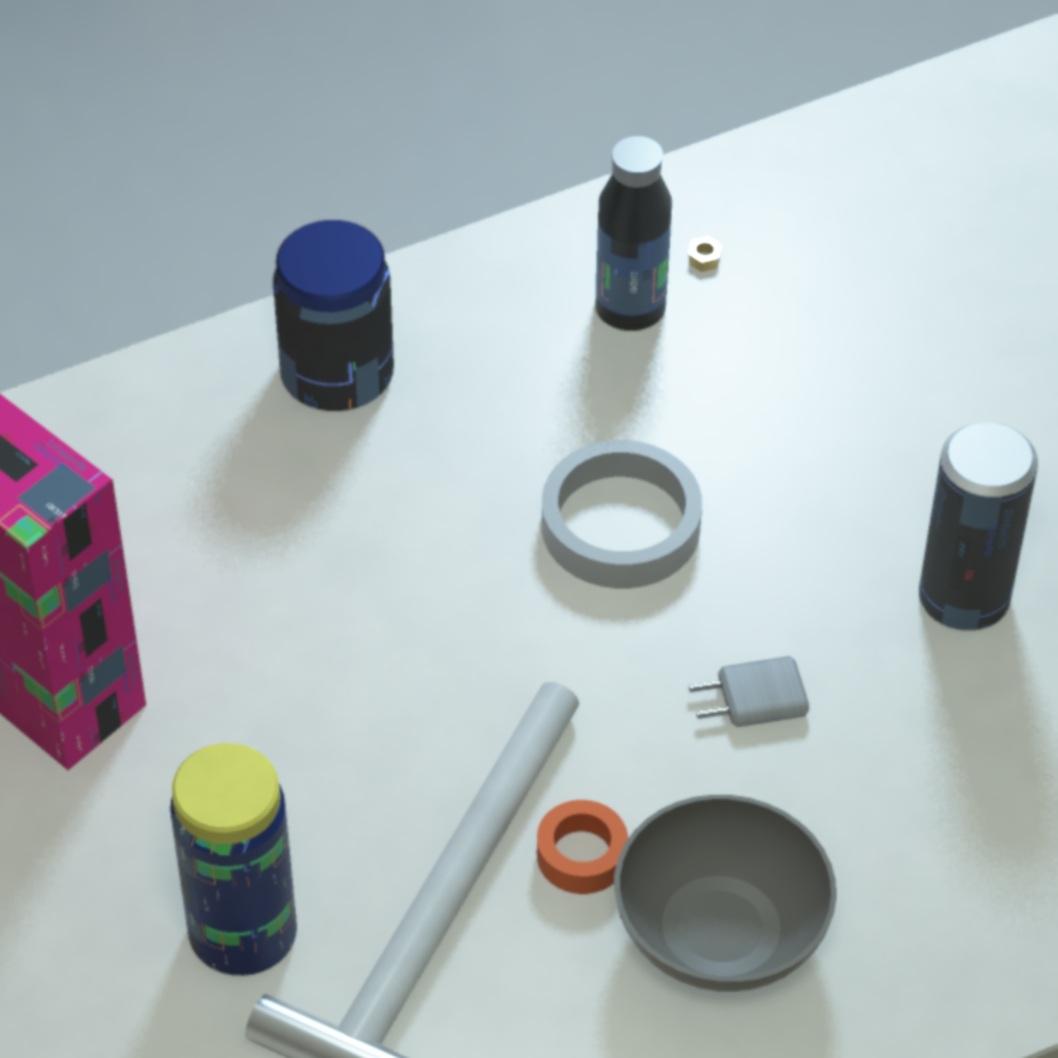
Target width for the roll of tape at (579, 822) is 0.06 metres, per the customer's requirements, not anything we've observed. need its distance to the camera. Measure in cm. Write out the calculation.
Physical size ≈ 4.6 cm
Endpoints: (538, 833), (617, 857)
Size in pixels = √((617 - 538)² + (857 - 833)²) = 83 px
Focal length ≈ 3290 px
Distance = focal length × physical size / size in pixels = 3290 × 4.6 / 83 = 182.3 cm
